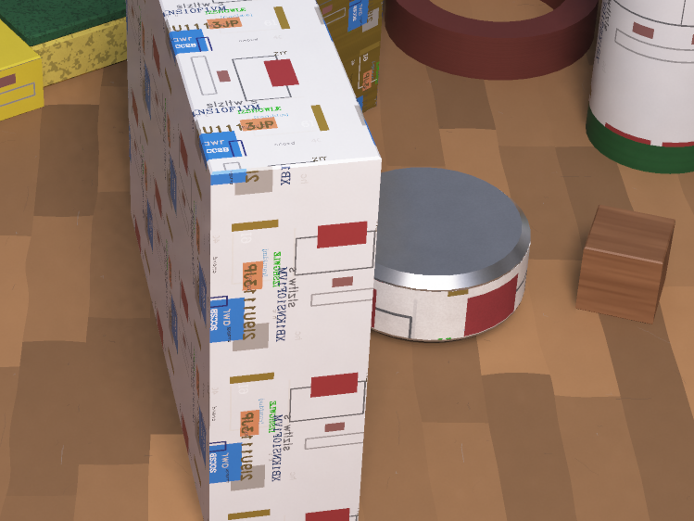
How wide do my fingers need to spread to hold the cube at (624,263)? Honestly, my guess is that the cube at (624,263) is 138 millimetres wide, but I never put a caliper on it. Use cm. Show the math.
Distance ≈ 86.1 cm
Edge pixels: (583, 255), (665, 272)
Apparent size = sqrt((665 - 583)^2 + (272 - 255)^2) = 84 px
Focal length ≈ 2090 px
Actual size = distance * apparent size / focal length = 86.1 * 84 / 2090 = 3.5 cm
